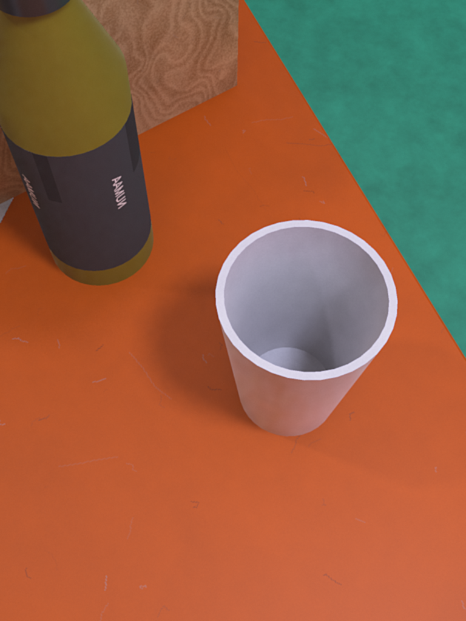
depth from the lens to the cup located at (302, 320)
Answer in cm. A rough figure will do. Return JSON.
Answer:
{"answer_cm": 34}
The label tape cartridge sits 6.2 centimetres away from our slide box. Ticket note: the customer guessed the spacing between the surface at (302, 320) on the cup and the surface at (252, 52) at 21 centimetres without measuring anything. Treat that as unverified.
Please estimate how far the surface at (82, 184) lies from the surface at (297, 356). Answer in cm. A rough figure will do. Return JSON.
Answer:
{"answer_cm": 13}
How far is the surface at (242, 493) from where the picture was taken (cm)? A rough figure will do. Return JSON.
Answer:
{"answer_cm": 33}
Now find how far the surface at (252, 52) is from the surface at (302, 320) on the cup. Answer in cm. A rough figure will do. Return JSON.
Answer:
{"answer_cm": 20}
